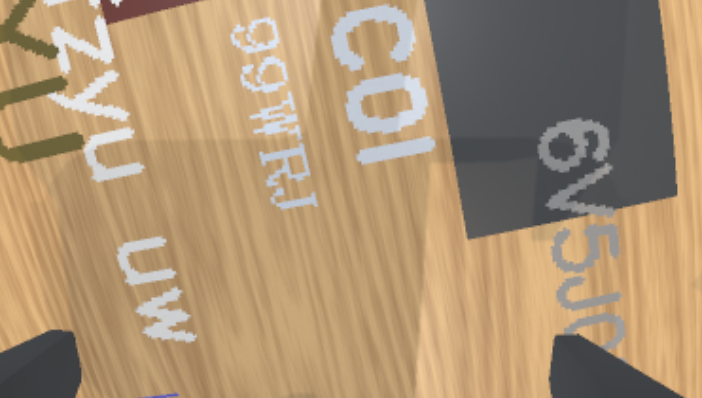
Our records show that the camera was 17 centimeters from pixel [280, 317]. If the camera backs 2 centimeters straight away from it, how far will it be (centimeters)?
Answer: 19 centimeters.
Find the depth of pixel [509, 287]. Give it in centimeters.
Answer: About 17 centimeters.
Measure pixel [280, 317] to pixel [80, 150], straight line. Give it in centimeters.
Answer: About 6 centimeters.
